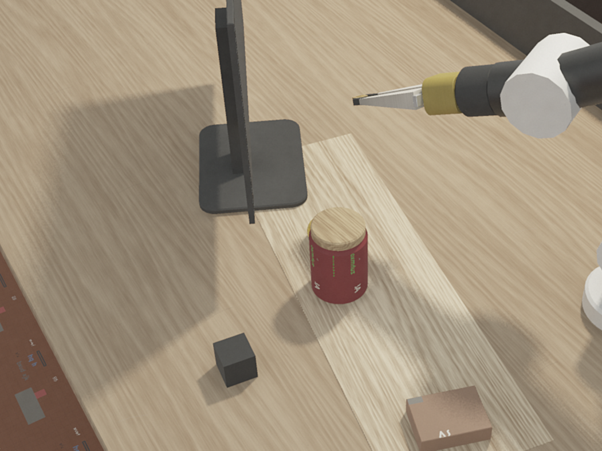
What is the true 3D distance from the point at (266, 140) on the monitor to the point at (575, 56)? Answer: It's about 0.626 meters.
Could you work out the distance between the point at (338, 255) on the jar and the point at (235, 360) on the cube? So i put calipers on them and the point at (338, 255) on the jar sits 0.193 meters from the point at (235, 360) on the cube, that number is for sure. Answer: 0.193 meters
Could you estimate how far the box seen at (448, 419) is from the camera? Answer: It's 1.188 meters away.
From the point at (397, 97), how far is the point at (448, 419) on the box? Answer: It comes to 0.427 meters.
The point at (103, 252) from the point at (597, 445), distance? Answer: I get 0.752 meters.
